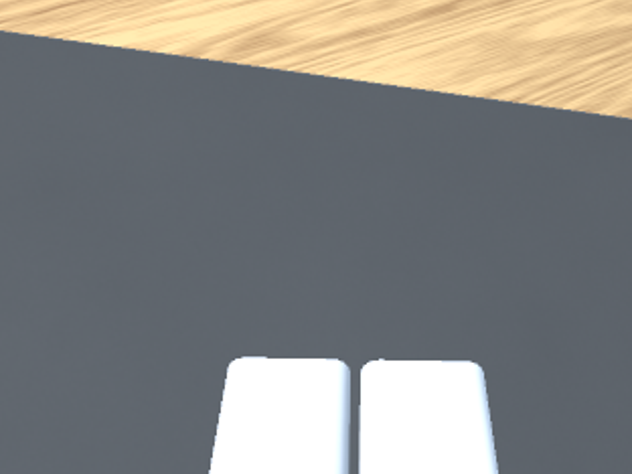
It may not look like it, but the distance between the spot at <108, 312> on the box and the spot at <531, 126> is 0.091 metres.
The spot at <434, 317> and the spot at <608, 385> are 0.035 metres apart.
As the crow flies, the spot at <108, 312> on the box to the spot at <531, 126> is 0.091 metres.
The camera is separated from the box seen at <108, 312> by 0.169 metres.
